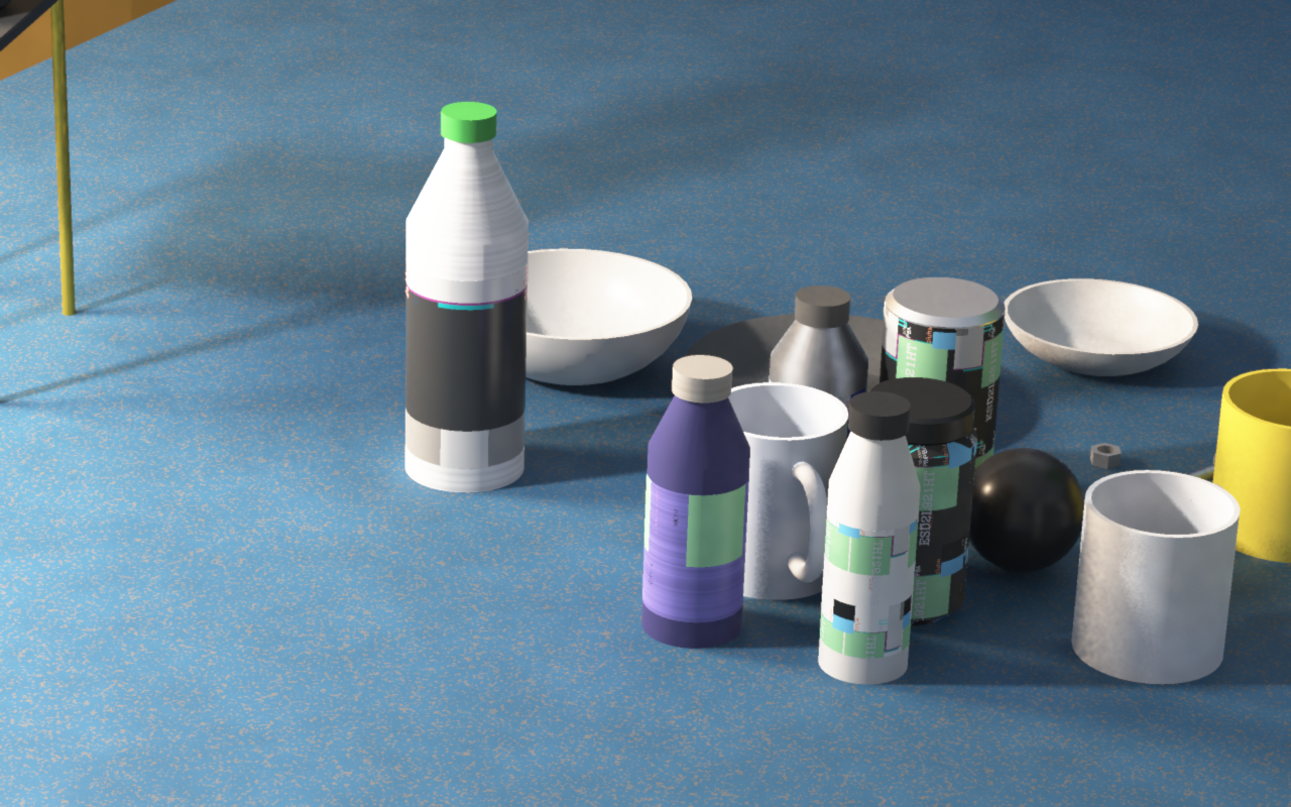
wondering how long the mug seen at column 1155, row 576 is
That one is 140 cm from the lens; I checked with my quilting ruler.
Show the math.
Depth = 140.0 cm (as stated)
Edge pixels: (1142, 681), (1166, 471)
Apparent span = sqrt((1166 - 1142)^2 + (681 - 471)^2) = 211 px
Focal length ≈ 3440 px
True span = depth * apparent span / focal length = 140.0 * 211 / 3440 = 8.6 cm
